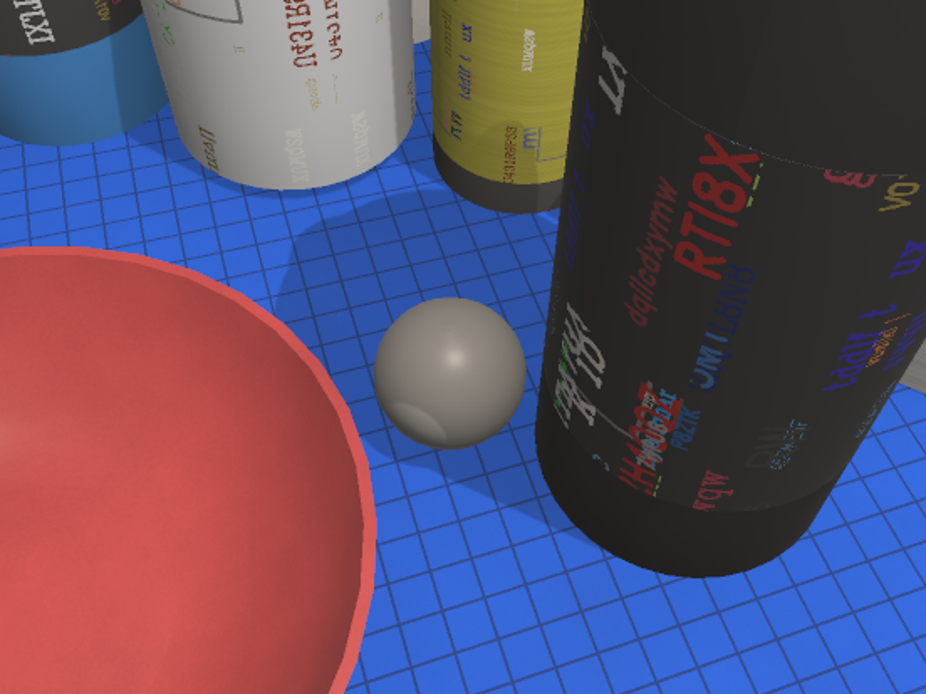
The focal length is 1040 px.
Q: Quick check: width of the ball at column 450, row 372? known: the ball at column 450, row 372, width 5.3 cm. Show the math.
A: Physical size = 5.3 cm (given)
There's nothing to calculate: the width is 5.3 cm.
